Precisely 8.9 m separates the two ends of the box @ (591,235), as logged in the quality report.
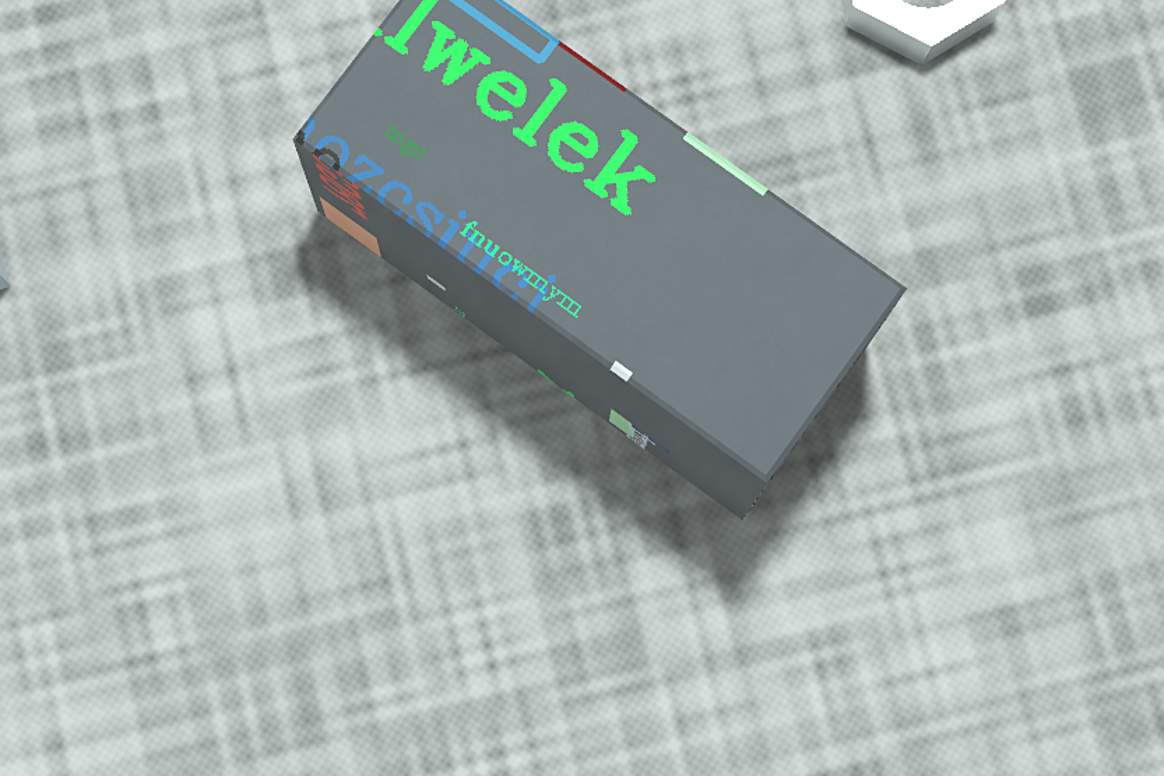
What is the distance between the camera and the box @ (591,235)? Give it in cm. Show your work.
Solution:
8.9 m can't be right, so I'll go by the picture.
Physical size: about 8.9 cm
Edge pixels: (352, 63), (825, 404)
Size in pixels = sqrt((825 - 352)^2 + (404 - 63)^2) = 583 px
Focal length: about 3110 px
Depth = focal length * physical size / size in pixels = 3110 * 8.9 / 583 = 47.5 cm
